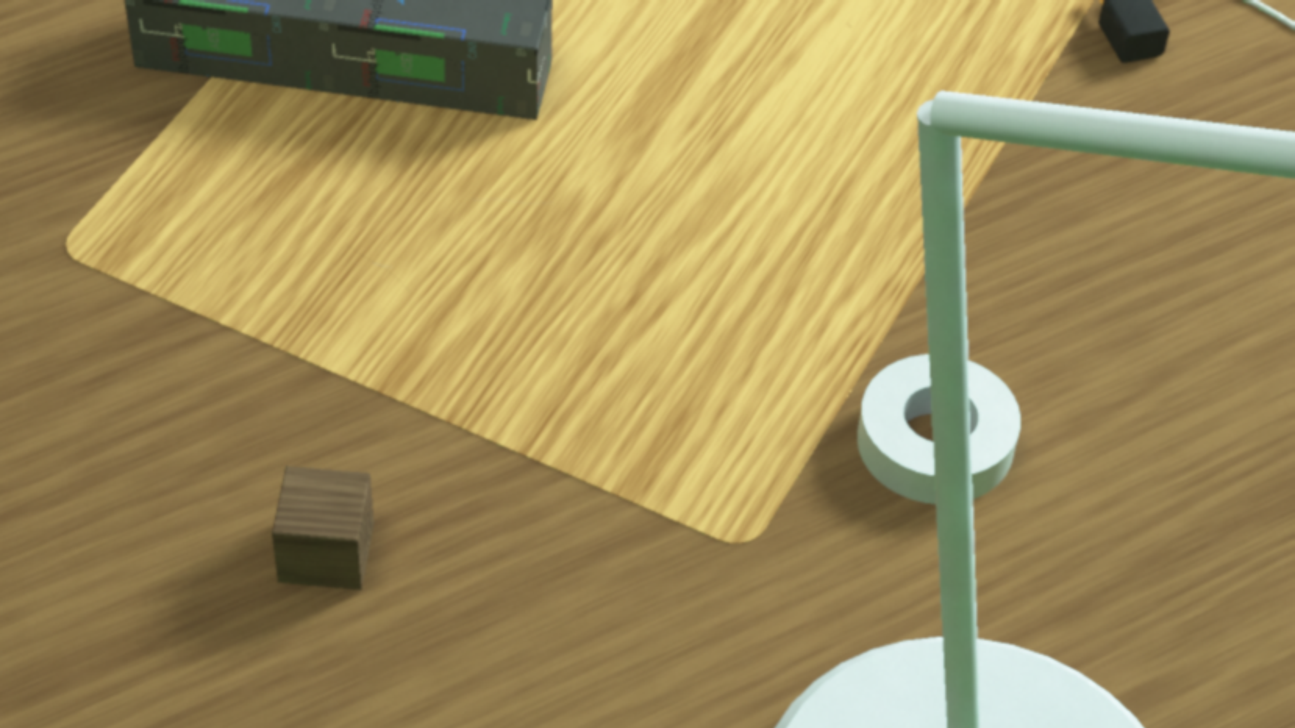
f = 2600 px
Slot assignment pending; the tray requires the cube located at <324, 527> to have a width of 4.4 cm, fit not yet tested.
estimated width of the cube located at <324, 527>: 3.9 cm
